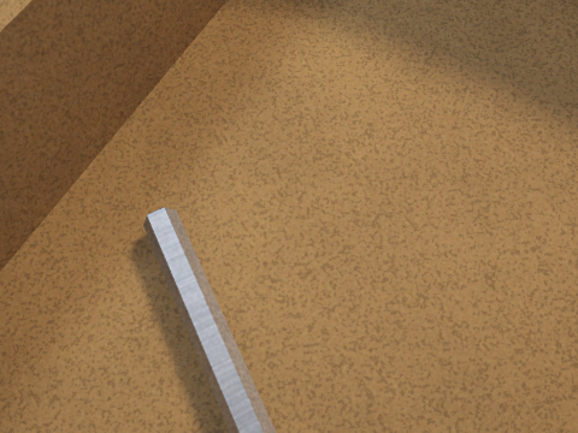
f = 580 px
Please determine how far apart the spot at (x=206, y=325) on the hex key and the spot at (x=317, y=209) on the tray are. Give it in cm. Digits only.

3.7

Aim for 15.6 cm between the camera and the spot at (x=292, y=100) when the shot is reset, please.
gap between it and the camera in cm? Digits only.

14.8

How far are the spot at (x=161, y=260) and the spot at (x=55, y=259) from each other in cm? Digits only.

2.7

